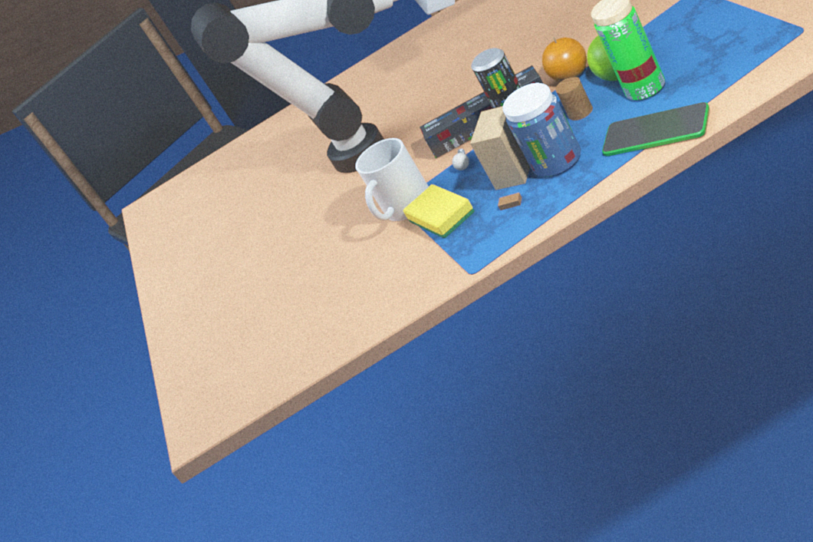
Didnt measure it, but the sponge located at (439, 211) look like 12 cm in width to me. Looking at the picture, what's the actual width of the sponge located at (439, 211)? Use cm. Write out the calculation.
Distance: about 177.2 cm
Edge pixels: (420, 226), (456, 194)
Span in the image = sqrt((456 - 420)^2 + (226 - 194)^2) = 48 px
Focal length: about 1230 px
Real span = distance * span in the image / focal length = 177.2 * 48 / 1230 = 6.9 cm
